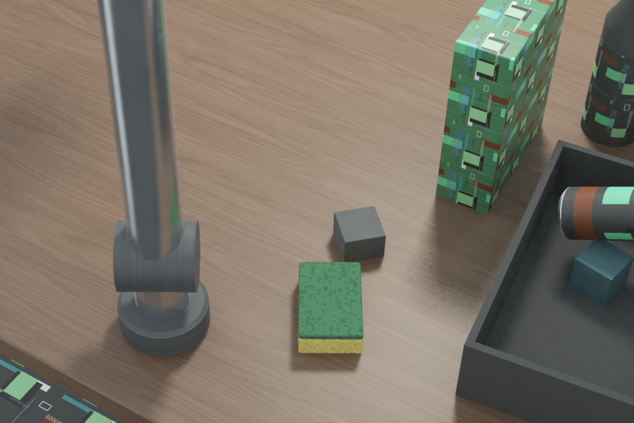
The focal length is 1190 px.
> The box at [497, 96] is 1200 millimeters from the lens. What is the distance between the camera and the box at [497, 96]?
1200 millimeters.
